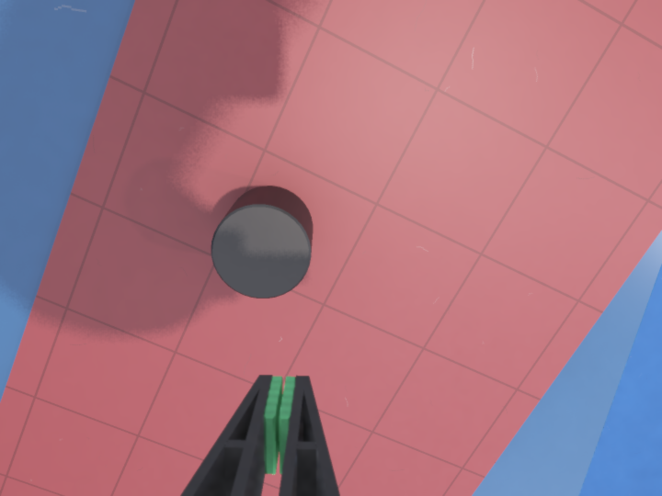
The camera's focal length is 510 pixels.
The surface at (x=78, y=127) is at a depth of 21 cm.
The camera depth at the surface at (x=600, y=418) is 26 cm.
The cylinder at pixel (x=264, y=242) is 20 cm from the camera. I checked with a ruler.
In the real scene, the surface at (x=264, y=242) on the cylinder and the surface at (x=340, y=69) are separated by 8 cm, point to point.
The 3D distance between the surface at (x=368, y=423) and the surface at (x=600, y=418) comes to 13 cm.
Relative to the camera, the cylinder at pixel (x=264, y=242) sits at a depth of 20 cm.
